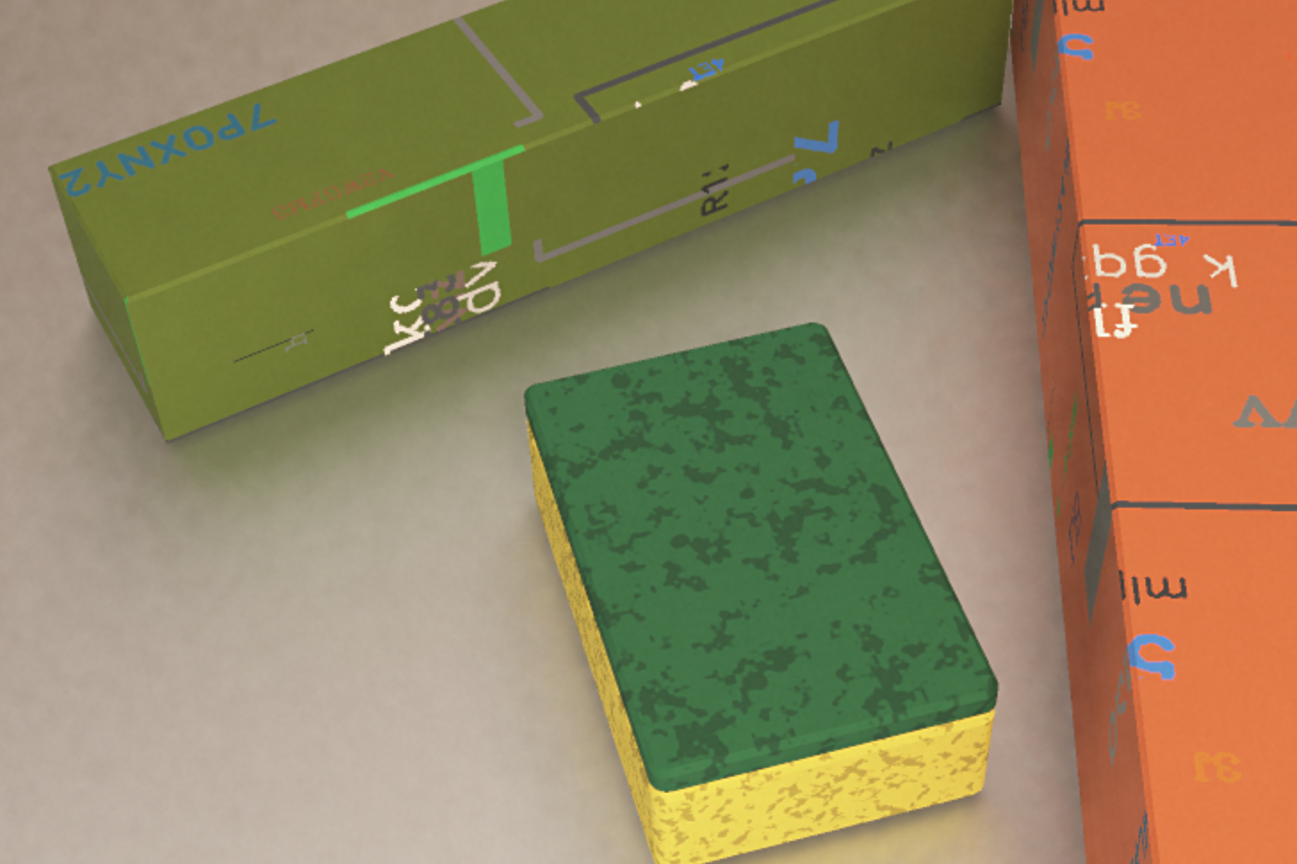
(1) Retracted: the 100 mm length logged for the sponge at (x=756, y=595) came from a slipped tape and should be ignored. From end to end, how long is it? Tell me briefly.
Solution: Along its longest axis, the sponge at (x=756, y=595) measures 91 mm.
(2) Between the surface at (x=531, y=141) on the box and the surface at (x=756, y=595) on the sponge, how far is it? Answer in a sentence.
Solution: The segment joining the surface at (x=756, y=595) on the sponge and the surface at (x=531, y=141) on the box has a length of 113 mm.
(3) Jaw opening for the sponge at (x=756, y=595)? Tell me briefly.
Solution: Edge to edge, the sponge at (x=756, y=595) spans 60 mm.
